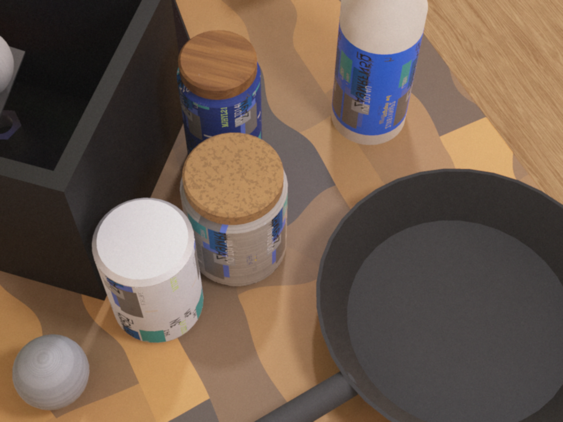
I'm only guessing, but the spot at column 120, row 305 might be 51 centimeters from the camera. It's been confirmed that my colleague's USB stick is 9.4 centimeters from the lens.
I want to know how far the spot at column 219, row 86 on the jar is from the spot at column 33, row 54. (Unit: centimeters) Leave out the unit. 22
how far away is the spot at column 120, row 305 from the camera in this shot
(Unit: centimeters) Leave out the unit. 68
